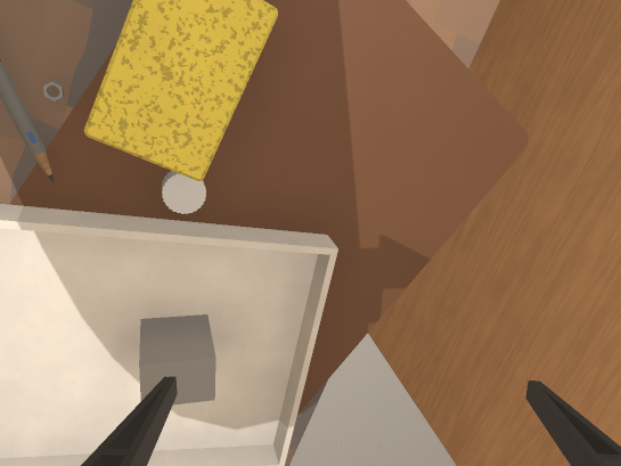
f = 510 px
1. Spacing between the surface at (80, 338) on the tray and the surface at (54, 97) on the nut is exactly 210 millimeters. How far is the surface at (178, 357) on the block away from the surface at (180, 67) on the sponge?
It comes to 225 millimeters.
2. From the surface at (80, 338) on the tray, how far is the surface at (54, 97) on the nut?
The answer is 210 millimeters.
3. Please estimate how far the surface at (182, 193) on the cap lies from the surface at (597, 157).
713 millimeters
